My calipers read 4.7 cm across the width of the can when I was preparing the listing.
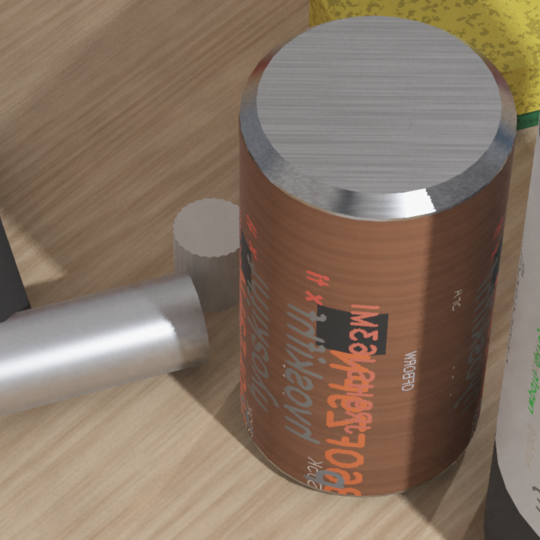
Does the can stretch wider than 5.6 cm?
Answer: no
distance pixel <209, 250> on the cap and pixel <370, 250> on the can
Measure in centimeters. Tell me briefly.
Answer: 8.3 cm
